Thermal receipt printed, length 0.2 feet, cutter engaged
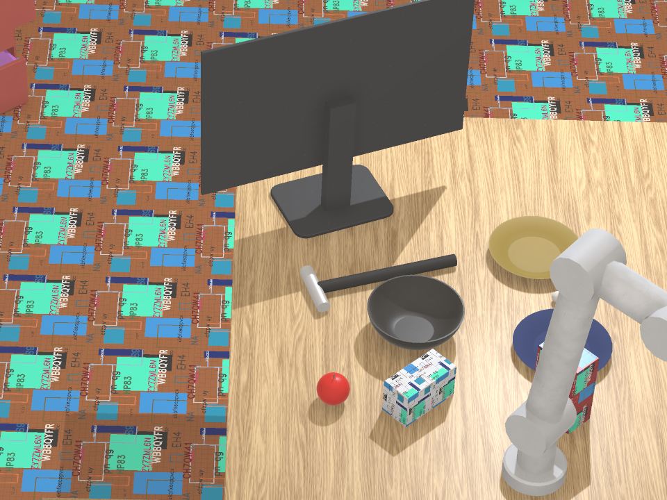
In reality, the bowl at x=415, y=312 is 0.6 feet wide.
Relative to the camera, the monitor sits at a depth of 15.4 feet.
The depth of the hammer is 15.4 feet.
